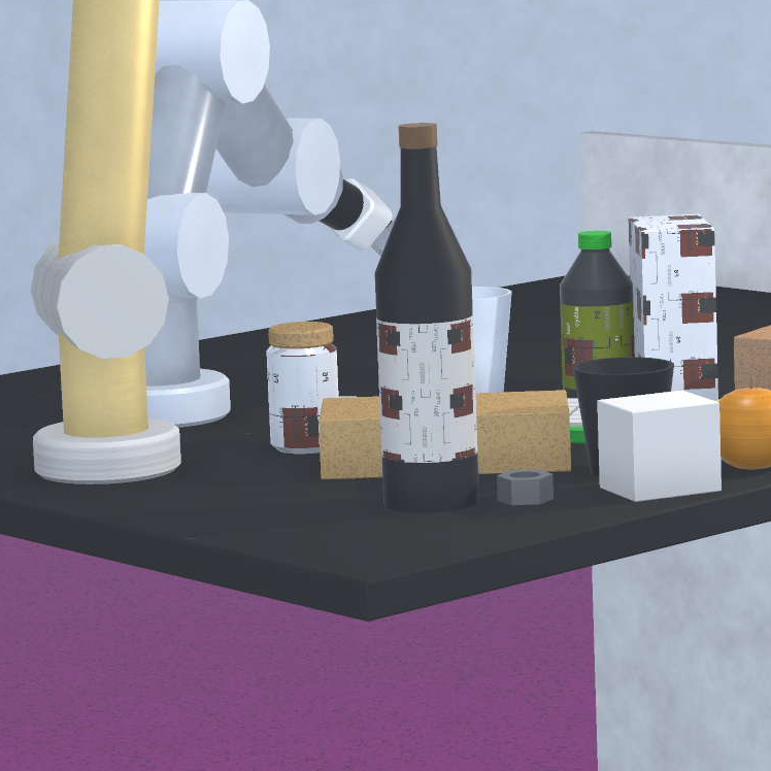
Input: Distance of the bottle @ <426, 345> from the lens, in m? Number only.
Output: 2.8
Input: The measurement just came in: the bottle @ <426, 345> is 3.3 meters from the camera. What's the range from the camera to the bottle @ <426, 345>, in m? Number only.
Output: 3.3
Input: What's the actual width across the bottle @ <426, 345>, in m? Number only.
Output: 0.1
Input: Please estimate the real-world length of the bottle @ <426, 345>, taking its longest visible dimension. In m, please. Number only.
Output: 0.4
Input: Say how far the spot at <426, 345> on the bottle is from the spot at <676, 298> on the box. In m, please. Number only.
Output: 0.5
